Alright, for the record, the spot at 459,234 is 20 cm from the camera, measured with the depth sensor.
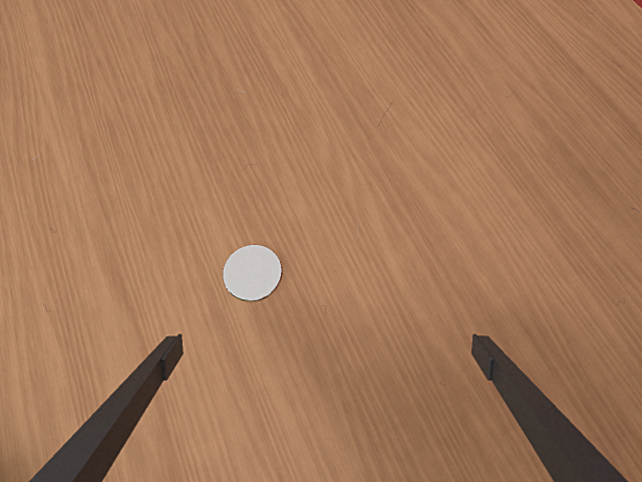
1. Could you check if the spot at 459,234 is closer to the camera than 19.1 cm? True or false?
False.
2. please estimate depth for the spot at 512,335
Approx. 18.2 cm.
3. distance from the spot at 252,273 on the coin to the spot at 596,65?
Approx. 19.2 cm.
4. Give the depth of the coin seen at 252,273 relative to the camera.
Approx. 19.6 cm.
